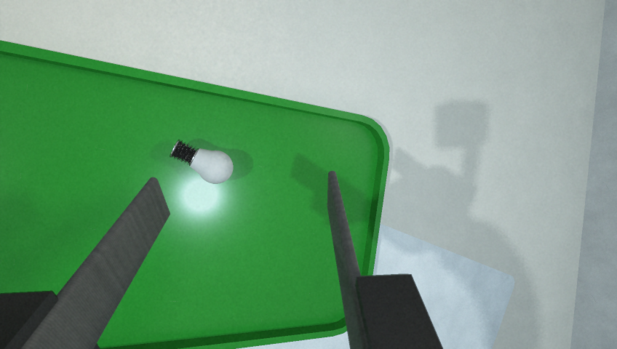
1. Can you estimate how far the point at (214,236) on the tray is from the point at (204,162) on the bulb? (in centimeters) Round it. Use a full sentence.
Measured point to point, the point at (204,162) on the bulb and the point at (214,236) on the tray are 6 centimeters apart.
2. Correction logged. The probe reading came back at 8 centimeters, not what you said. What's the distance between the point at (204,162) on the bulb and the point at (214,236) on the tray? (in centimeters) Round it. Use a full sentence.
From the point at (204,162) on the bulb to the point at (214,236) on the tray it is 8 centimeters.
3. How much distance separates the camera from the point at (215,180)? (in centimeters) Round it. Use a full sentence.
The point at (215,180) has a depth from the camera of 24 centimeters.
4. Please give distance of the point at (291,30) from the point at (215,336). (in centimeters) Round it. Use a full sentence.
Measured in 3D, the distance from the point at (291,30) to the point at (215,336) is 32 centimeters.
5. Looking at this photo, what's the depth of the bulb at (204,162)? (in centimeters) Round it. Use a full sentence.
The bulb at (204,162) is at a depth of 24 centimeters.
